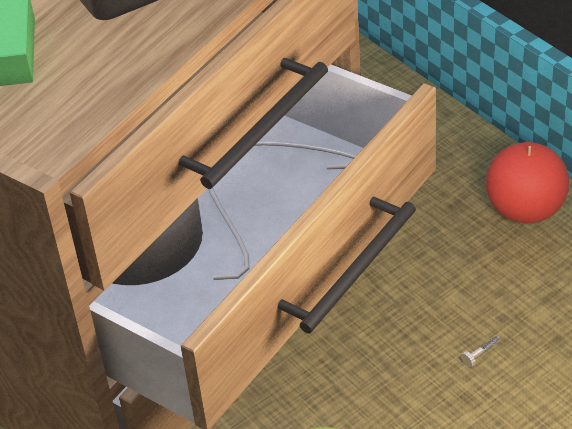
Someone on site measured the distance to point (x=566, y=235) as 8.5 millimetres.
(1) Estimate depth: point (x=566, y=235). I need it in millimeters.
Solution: 8.5 millimetres can't be right. It looks like about 1402 millimetres.
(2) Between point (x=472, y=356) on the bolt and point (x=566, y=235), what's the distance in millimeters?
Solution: around 185 millimetres
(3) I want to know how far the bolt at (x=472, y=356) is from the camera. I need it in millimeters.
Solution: around 1290 millimetres
